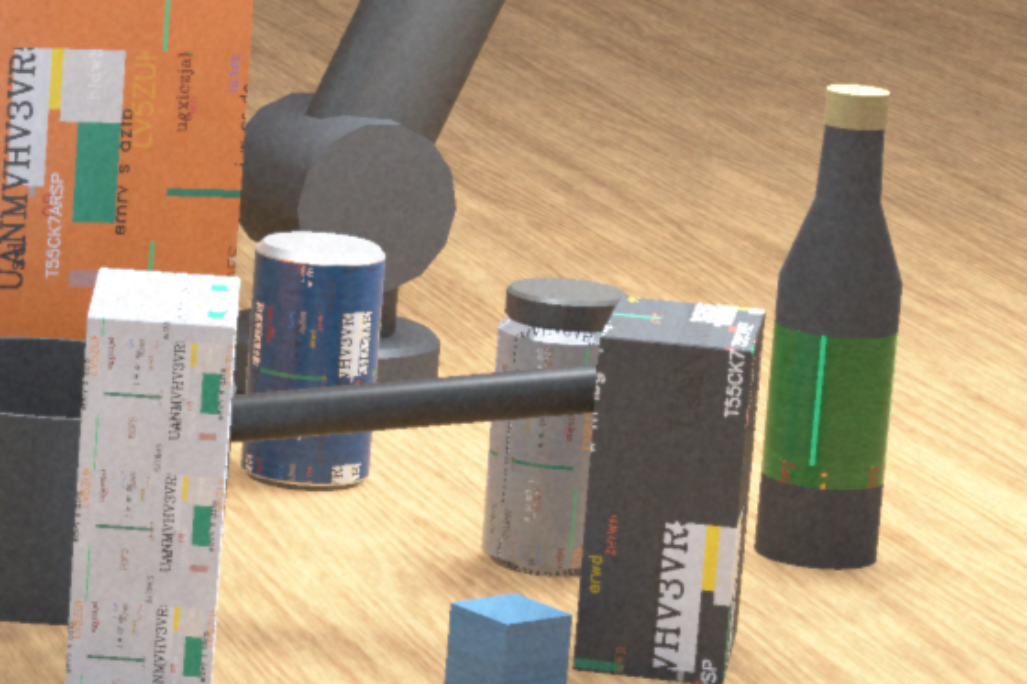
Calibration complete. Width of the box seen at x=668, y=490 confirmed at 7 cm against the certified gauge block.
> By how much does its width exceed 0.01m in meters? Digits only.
0.06
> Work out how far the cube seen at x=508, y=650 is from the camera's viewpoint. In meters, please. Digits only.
2.02
